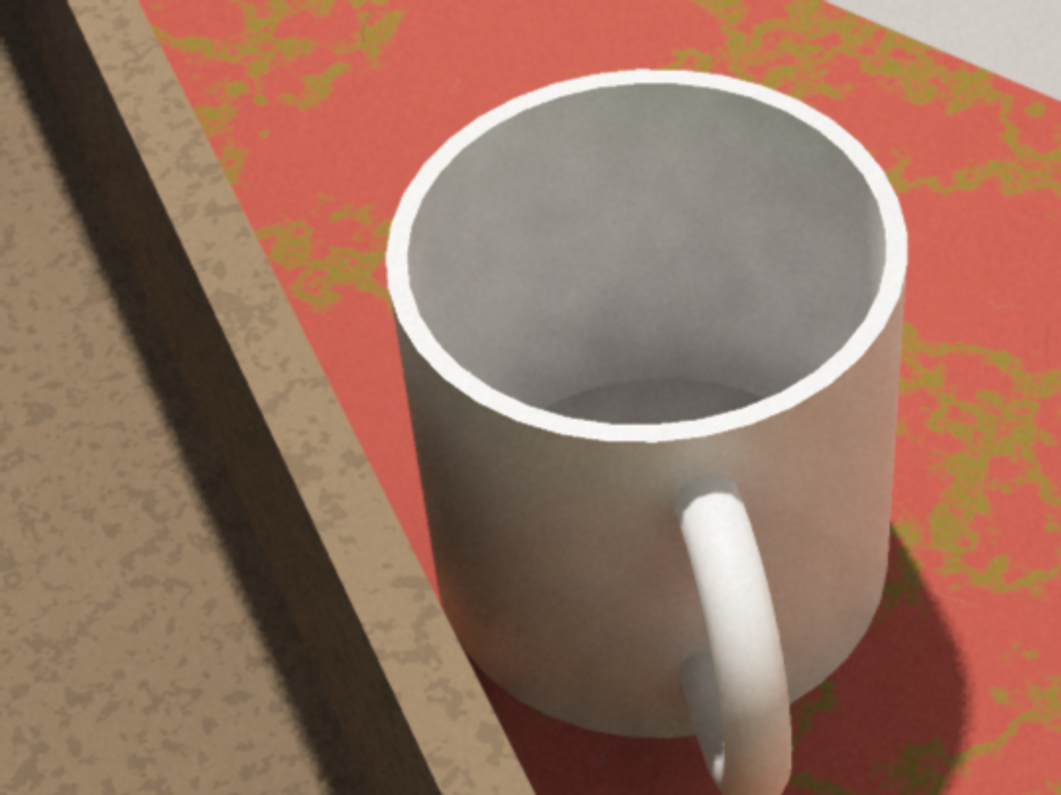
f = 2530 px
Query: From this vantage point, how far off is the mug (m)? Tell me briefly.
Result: Around 0.449 m.
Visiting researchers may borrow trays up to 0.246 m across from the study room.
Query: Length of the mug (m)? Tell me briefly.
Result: Estimated 0.108 m.
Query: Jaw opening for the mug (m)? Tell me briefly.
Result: About 0.076 m across.
